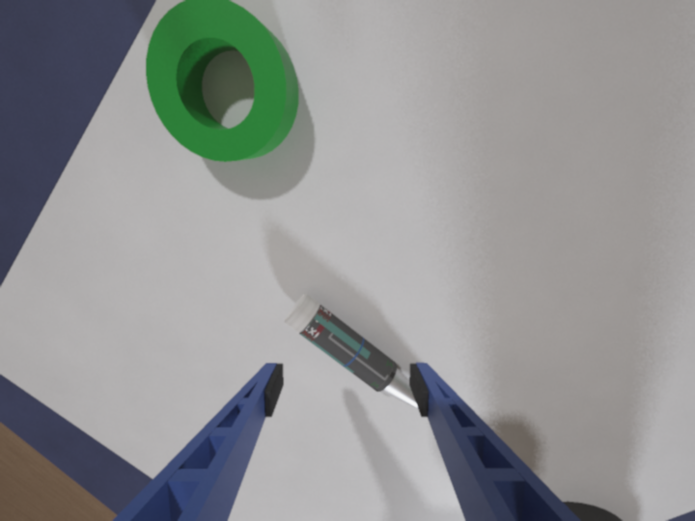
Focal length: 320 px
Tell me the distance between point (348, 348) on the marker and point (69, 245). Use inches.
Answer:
~6.6 in
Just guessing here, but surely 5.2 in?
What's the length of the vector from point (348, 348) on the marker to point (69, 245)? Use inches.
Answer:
~6.6 in
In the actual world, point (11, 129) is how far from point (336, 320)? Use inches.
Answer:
~7.5 in
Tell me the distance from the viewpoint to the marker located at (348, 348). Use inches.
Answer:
~6.4 in
